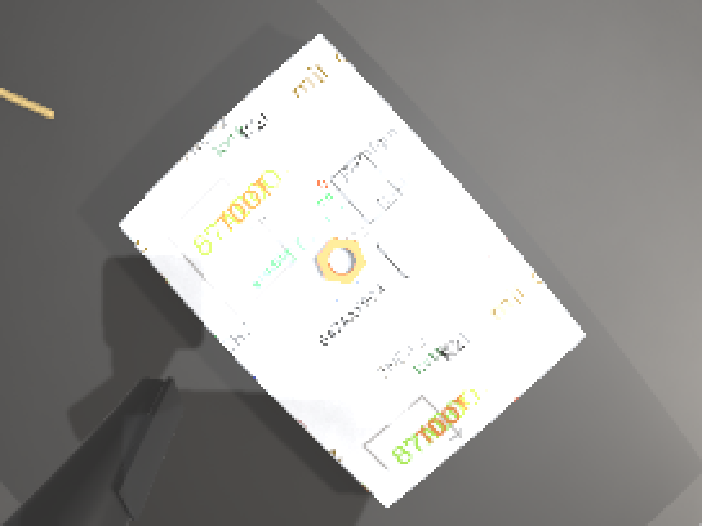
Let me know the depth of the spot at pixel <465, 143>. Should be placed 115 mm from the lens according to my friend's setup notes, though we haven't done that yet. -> 261 mm
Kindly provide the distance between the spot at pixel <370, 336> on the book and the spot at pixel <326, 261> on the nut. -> 41 mm
